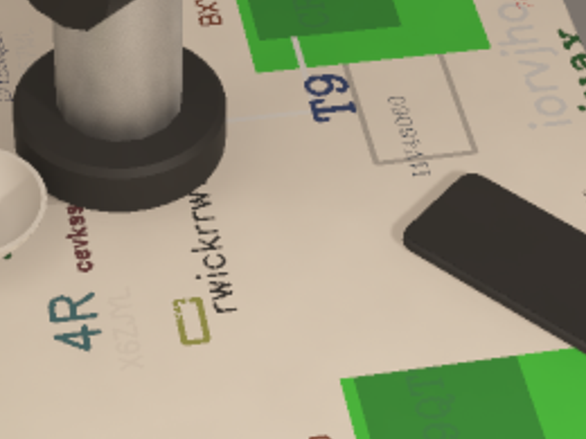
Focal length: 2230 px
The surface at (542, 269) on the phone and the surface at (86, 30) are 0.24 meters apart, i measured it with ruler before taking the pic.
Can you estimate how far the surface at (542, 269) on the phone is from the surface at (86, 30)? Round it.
0.24 meters.
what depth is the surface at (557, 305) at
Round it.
1.02 meters.
